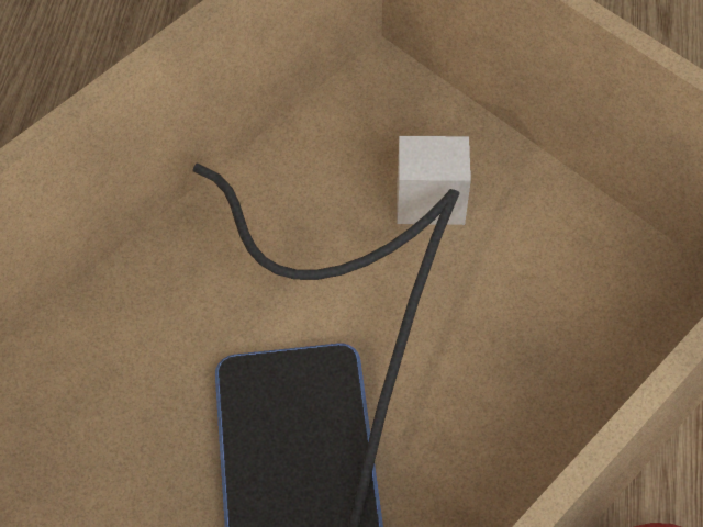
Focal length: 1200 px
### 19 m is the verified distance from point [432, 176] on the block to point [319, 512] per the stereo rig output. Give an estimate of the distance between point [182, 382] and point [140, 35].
About 24.6cm.

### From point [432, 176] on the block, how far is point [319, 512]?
About 18.7cm, going by the photo. Is 19 m a typo?

